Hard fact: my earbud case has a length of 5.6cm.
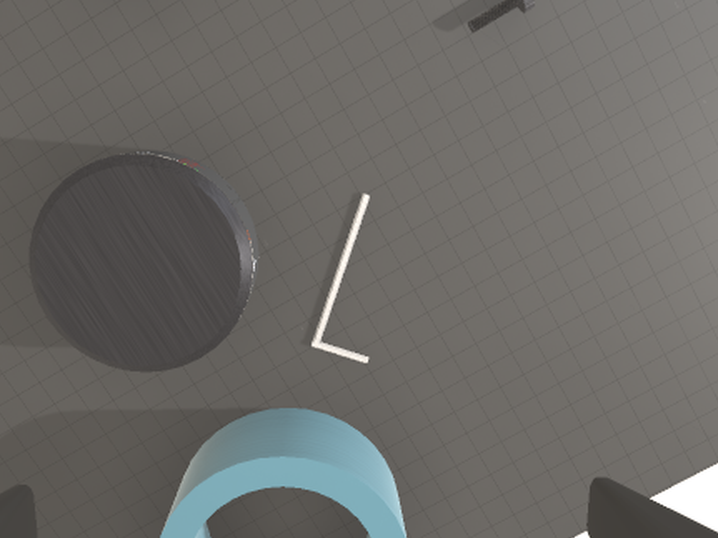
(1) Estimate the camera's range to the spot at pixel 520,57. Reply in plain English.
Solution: The camera is 29.9cm from the spot at pixel 520,57.
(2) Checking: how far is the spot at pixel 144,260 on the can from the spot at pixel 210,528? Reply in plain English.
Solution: ~13.7cm
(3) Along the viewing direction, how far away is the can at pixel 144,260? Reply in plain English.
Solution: Looks like 27.2cm.
